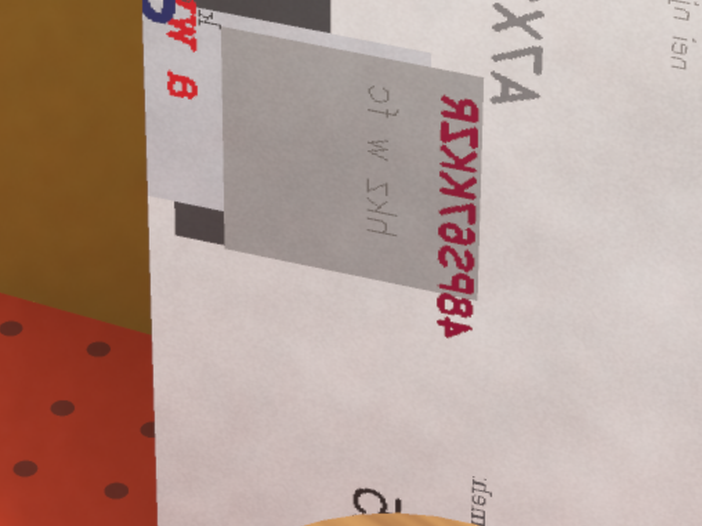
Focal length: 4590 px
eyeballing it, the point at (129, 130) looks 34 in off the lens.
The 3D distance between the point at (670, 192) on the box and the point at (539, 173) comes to 0.9 in.
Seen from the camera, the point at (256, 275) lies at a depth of 32.3 in.
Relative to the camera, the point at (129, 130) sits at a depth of 36.8 in.
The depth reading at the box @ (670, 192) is 30.7 in.
